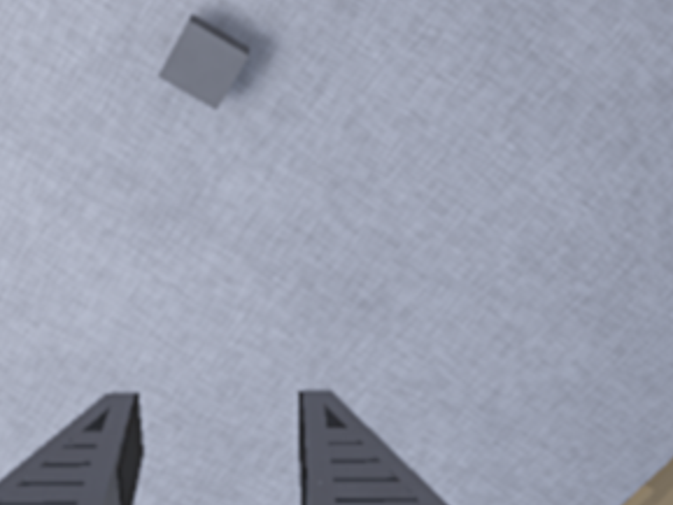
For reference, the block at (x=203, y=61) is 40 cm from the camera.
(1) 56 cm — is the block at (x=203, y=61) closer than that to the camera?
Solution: yes
